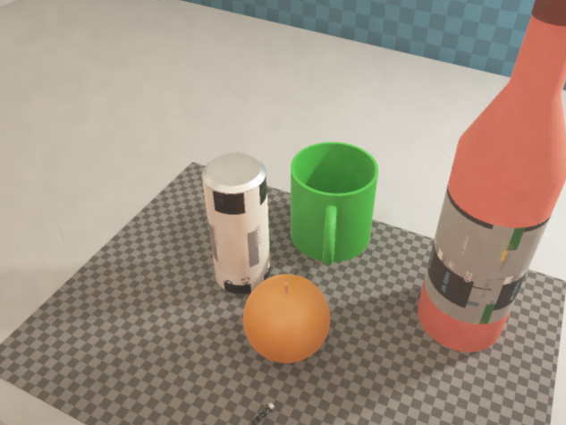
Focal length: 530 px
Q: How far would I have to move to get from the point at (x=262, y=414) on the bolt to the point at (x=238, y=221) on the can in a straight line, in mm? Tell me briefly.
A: ~152 mm
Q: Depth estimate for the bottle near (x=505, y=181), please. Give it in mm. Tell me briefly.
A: 341 mm.
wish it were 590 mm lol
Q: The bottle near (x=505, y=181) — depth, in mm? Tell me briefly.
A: Maybe 341 mm.
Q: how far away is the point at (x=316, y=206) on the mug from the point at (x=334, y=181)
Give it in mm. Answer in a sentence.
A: I get 88 mm.
